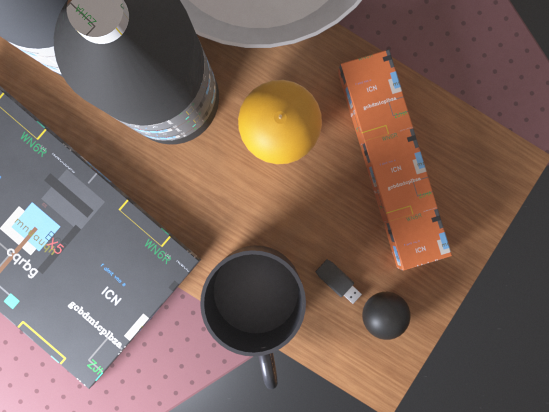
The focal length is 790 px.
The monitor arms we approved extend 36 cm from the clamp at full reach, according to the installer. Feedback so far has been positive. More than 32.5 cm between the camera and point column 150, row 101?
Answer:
Yes.
